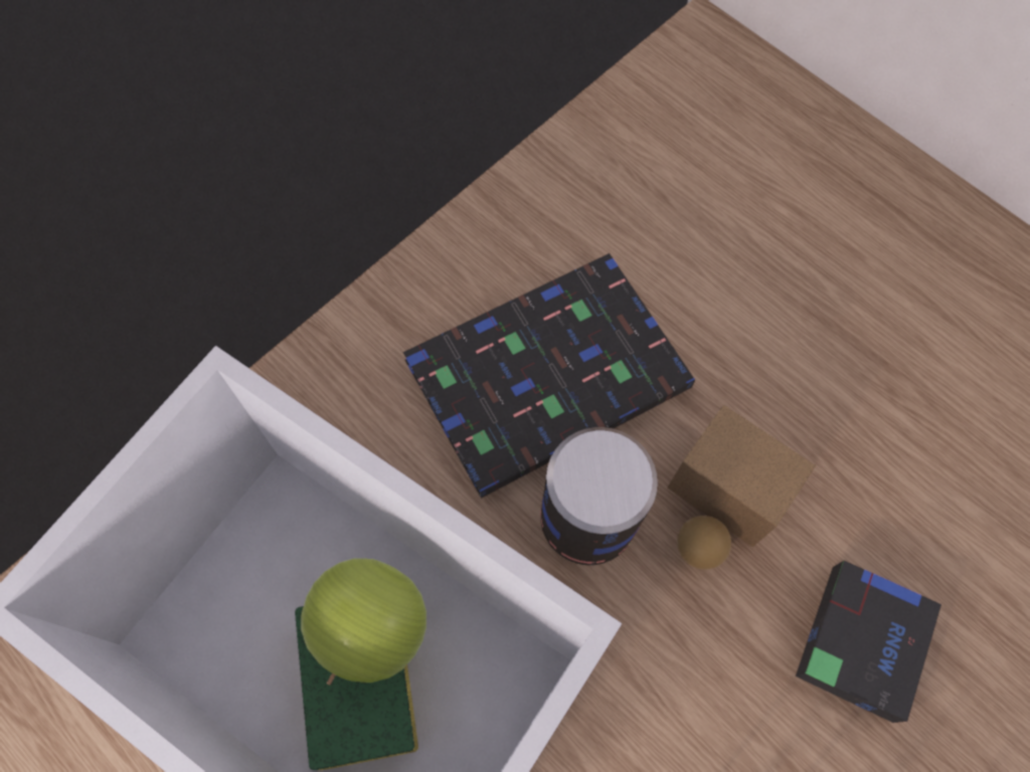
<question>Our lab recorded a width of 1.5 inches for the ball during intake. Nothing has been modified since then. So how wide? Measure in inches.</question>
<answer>1.5 inches</answer>
